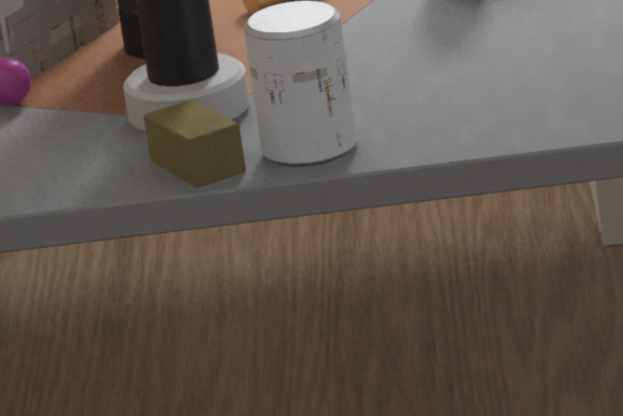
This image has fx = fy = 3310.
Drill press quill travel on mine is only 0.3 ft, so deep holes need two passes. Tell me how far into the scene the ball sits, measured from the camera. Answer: 8.9 ft
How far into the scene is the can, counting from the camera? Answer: 8.2 ft
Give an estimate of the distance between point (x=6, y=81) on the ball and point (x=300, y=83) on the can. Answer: 1.1 ft
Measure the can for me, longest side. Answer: 0.4 ft
